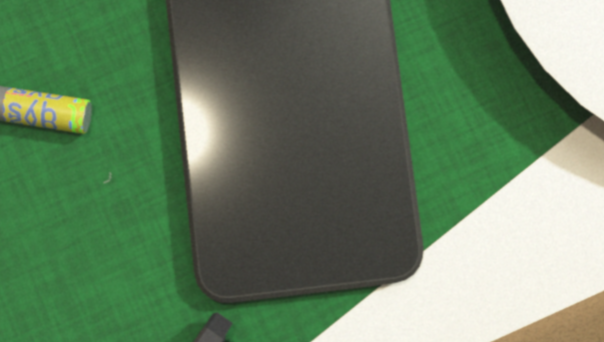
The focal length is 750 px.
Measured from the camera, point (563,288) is 9 inches away.
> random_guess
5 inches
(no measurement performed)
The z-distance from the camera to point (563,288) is 9 inches.
